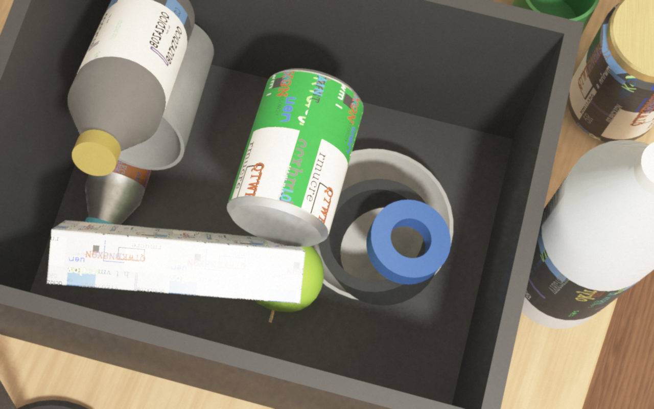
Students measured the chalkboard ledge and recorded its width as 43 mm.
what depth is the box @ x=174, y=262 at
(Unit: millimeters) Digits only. 733
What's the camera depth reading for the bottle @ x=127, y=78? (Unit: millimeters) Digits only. 732
